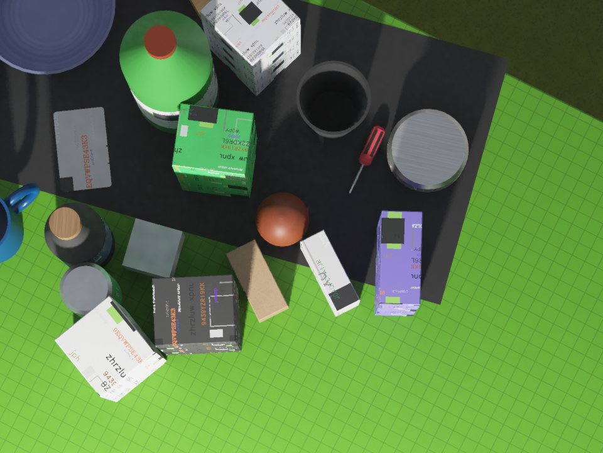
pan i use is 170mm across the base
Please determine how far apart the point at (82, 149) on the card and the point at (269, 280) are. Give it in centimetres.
My estimate is 25 cm.
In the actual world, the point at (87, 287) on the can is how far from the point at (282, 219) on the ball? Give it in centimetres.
About 22 cm, straight-line.
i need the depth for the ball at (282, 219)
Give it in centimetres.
Around 243 cm.
